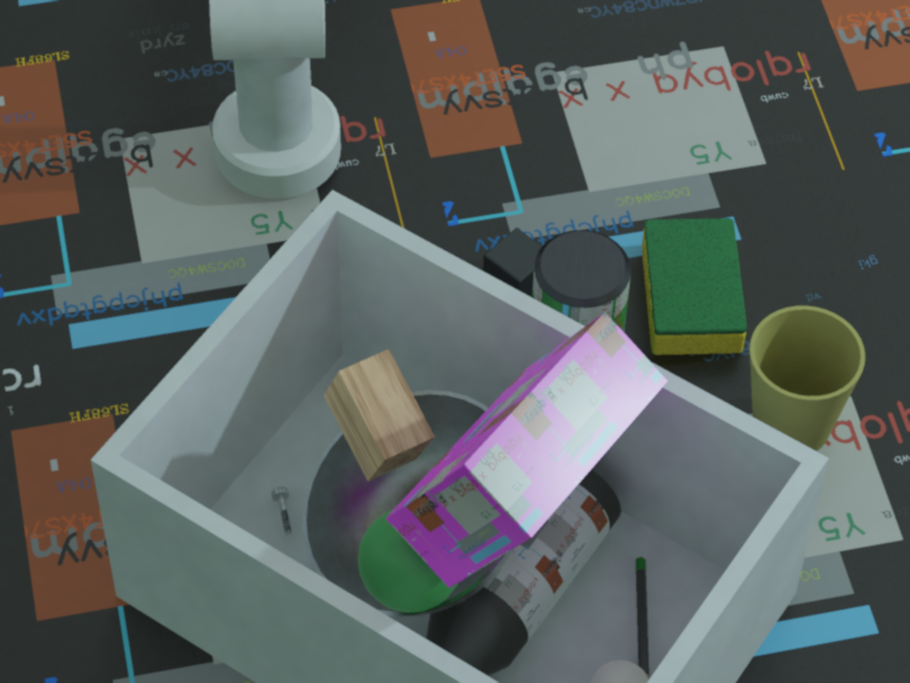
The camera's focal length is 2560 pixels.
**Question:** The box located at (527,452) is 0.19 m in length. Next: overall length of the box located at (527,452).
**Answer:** 0.19 m

